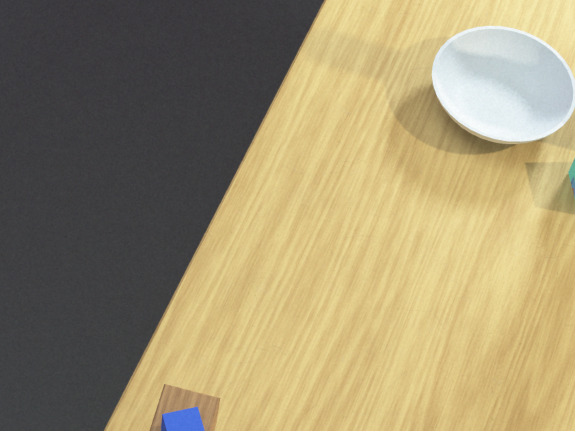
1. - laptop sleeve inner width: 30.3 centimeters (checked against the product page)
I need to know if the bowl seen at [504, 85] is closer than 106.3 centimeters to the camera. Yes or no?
No
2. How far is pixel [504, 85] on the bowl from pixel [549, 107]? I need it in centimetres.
4.4 centimeters
